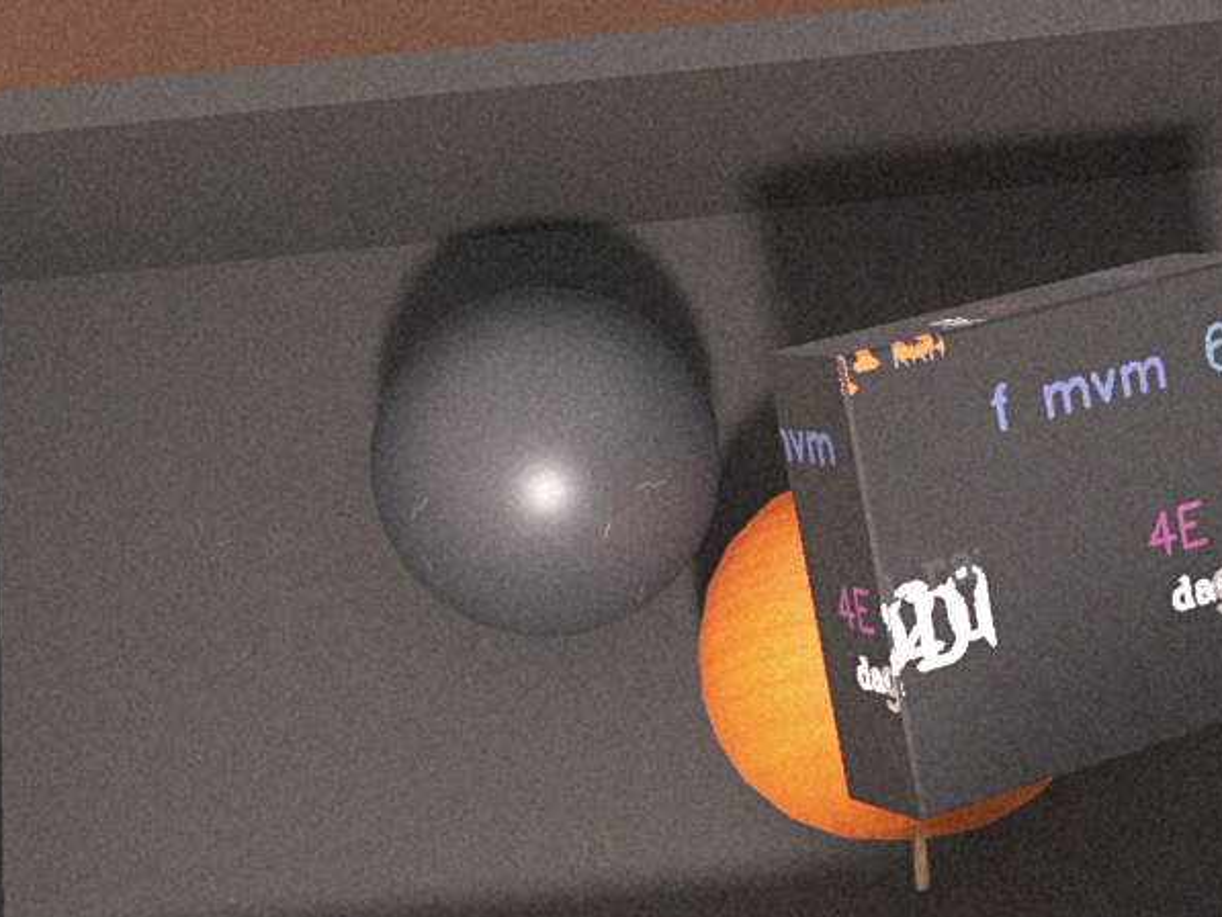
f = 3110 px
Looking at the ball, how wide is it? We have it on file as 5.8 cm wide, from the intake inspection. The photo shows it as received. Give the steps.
Physical size = 5.8 cm (from the question)
There's nothing to calculate: the width is 5.8 cm.
